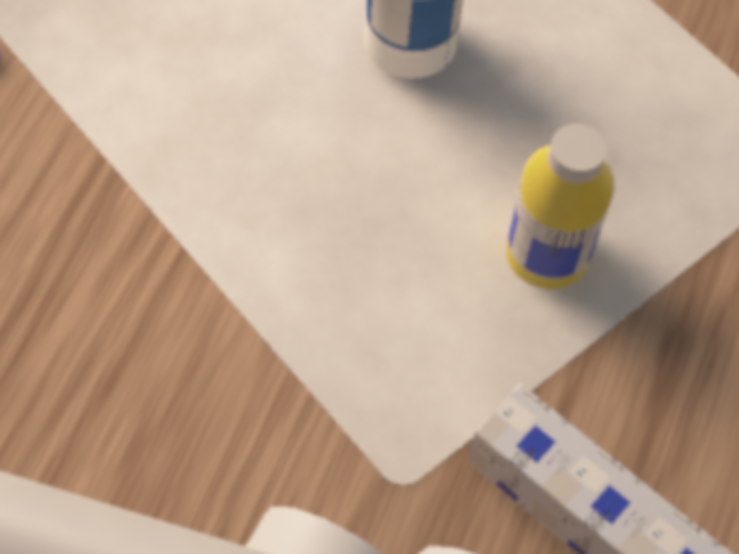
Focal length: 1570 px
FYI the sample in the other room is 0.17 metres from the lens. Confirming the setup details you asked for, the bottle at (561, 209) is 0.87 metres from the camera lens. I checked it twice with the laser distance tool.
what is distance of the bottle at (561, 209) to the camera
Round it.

0.87 metres

